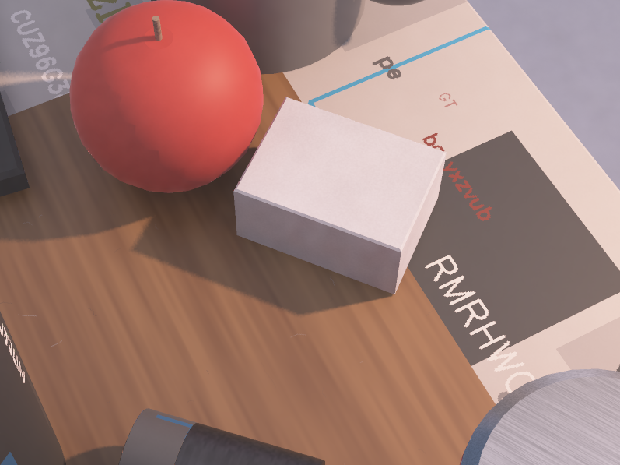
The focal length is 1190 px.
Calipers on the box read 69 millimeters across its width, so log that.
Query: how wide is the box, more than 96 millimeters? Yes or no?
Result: no
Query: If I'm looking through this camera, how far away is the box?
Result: That's 430 millimeters.
